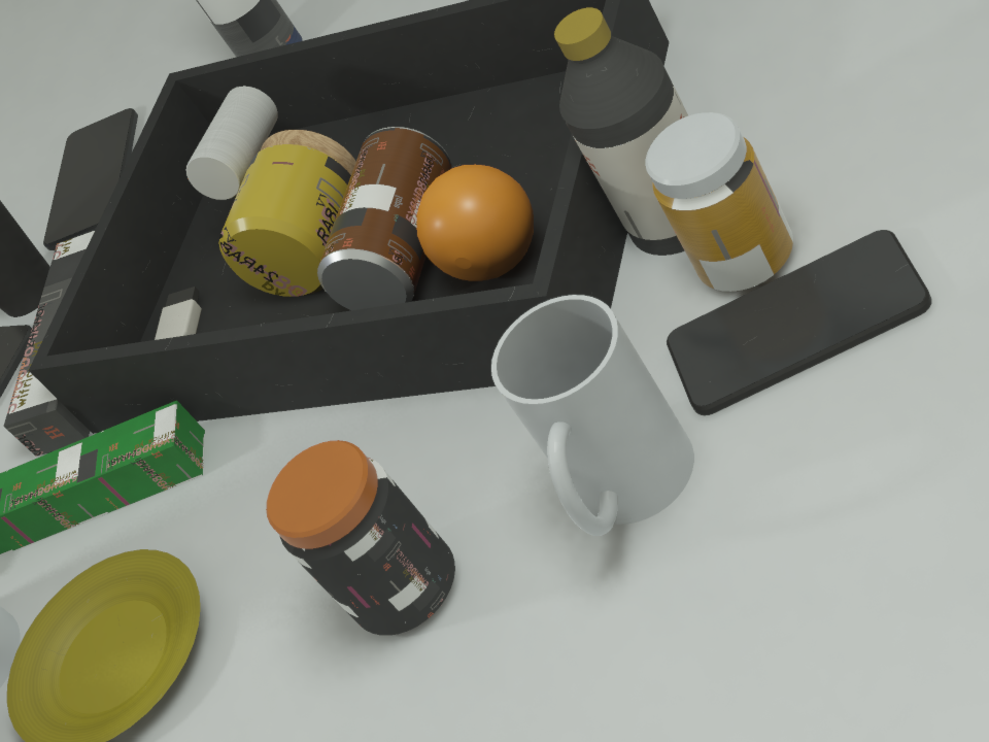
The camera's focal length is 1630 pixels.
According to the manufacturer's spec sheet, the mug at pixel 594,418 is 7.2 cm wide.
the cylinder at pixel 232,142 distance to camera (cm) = 119.3
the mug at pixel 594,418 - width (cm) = 7.2
